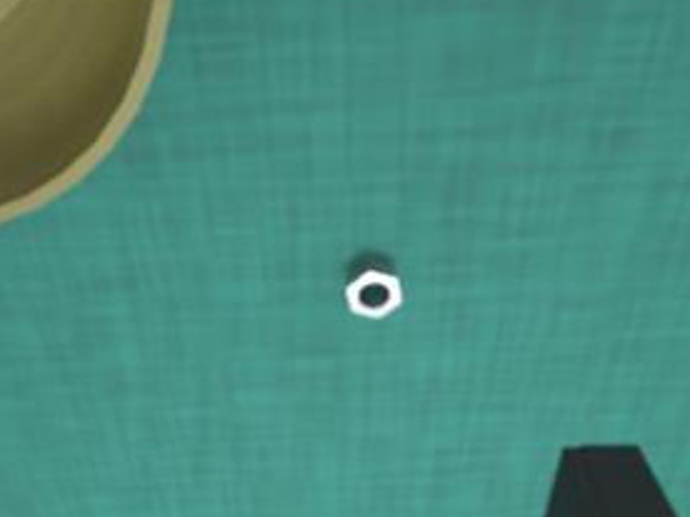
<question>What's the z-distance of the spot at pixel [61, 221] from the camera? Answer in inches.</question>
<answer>The camera sees the spot at pixel [61, 221] at a depth of 7.9 inches.</answer>
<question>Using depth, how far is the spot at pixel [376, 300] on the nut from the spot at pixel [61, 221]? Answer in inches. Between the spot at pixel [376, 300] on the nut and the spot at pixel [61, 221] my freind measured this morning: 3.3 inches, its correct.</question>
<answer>Between the spot at pixel [376, 300] on the nut and the spot at pixel [61, 221], the distance is 3.3 inches.</answer>
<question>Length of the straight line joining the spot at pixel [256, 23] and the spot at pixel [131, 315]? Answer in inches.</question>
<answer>Between the spot at pixel [256, 23] and the spot at pixel [131, 315], the distance is 3.4 inches.</answer>
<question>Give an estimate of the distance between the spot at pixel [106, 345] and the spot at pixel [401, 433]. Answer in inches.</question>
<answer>The Euclidean distance from the spot at pixel [106, 345] to the spot at pixel [401, 433] measures 3.7 inches.</answer>
